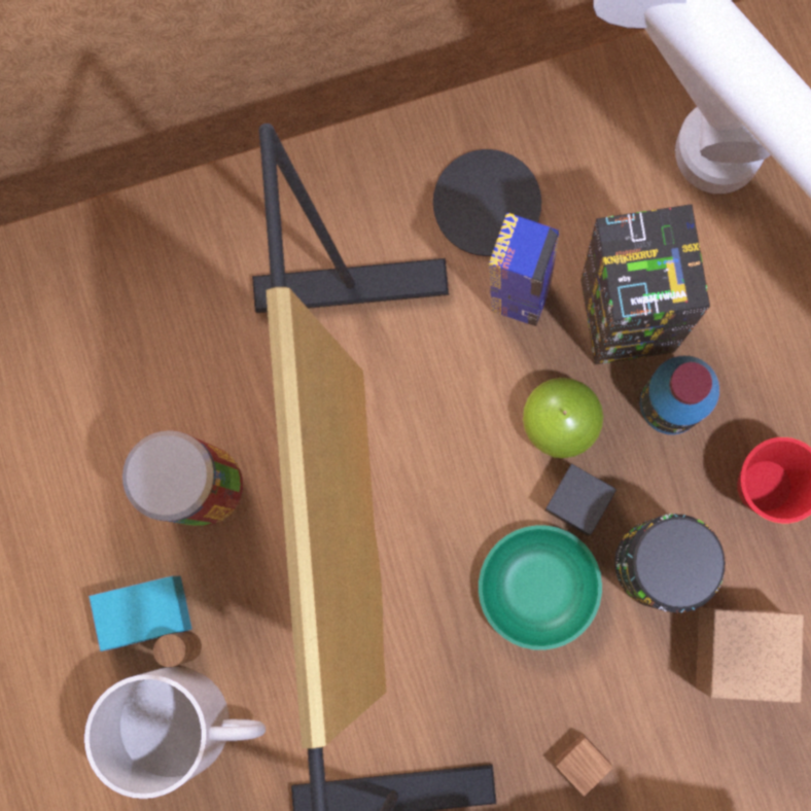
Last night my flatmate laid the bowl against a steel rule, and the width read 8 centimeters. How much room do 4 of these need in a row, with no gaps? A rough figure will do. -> 32 centimeters
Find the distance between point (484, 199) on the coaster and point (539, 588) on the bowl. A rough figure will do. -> 27 centimeters
